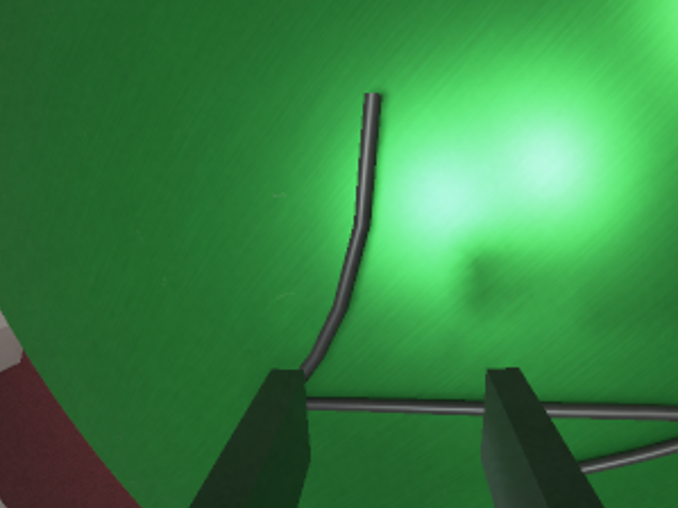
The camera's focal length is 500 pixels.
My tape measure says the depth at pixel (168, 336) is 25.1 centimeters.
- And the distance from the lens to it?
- 25.1 centimeters
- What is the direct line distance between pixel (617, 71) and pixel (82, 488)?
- 273.4 centimeters
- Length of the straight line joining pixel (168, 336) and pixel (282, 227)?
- 10 centimeters
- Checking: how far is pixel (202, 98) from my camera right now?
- 20.4 centimeters
